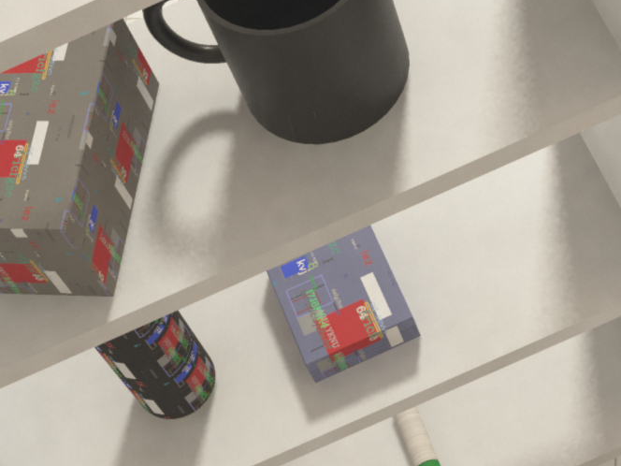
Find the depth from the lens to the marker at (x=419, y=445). 1.24 m.
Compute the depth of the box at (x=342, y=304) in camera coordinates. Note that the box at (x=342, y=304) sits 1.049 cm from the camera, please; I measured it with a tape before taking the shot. I think there's been a mix-up: it looks like 1.049 m, not 1.049 cm.
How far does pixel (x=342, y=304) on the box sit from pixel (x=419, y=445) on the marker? 0.23 m.
